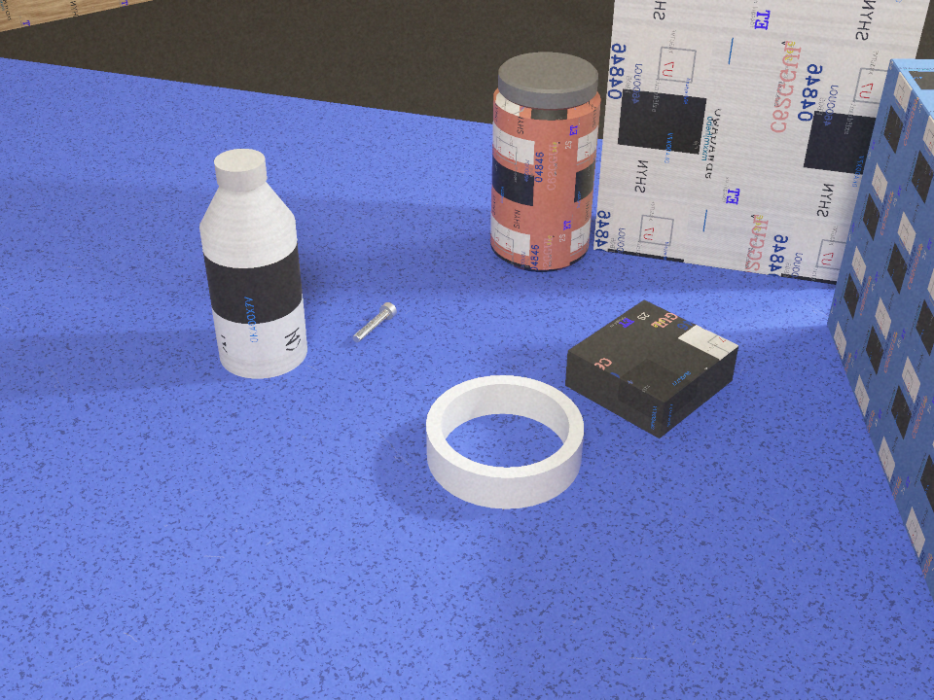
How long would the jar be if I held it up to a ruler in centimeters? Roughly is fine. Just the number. 16
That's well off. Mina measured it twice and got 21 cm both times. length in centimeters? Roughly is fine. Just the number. 21
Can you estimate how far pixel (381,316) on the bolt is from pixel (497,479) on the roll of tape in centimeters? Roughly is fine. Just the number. 26
